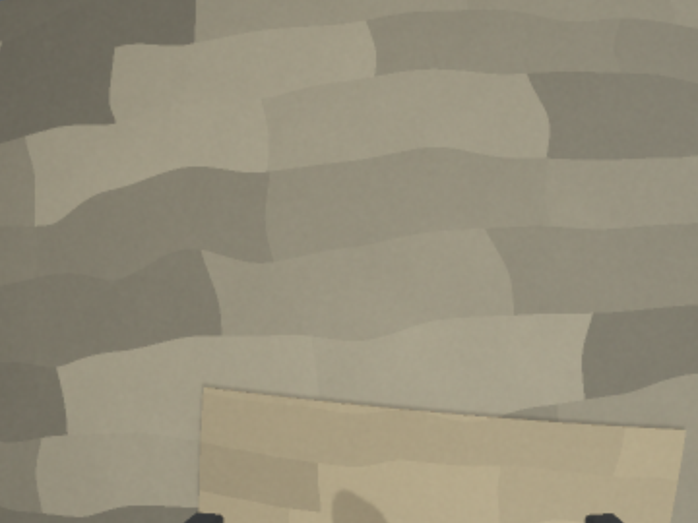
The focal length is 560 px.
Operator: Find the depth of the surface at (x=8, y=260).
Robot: 29.8 cm.
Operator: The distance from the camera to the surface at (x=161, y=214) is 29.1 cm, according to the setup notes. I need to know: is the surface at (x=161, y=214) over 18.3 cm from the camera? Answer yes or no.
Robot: Yes.
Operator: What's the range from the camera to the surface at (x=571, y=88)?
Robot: 28.1 cm.
